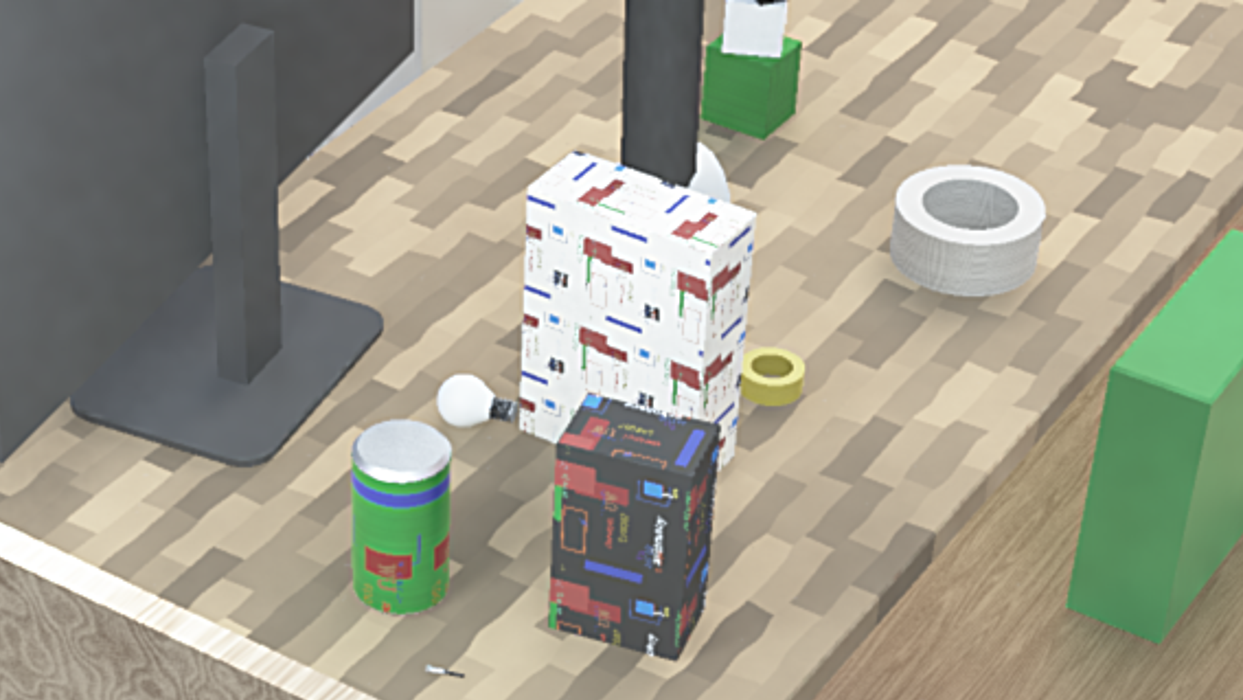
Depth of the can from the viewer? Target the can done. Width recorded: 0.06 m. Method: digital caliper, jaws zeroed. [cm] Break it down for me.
True size = 6.0 cm (as stated)
Edge pixels: (354, 517), (448, 517)
Size in pixels = 448 - 354 = 94 px
Focal length ≈ 2920 px
Depth = focal length * true size / size in pixels = 2920 * 6.0 / 94 = 186.4 cm
